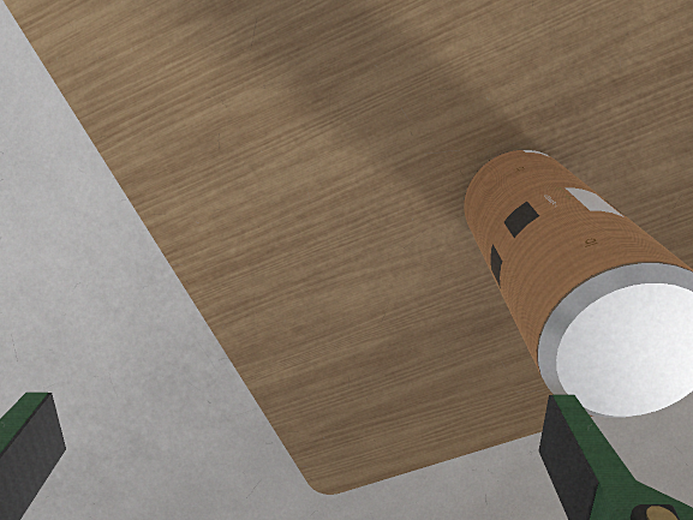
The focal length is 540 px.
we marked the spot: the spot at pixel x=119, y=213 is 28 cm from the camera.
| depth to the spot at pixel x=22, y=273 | 29.6 cm |
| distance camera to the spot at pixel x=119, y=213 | 28 cm |
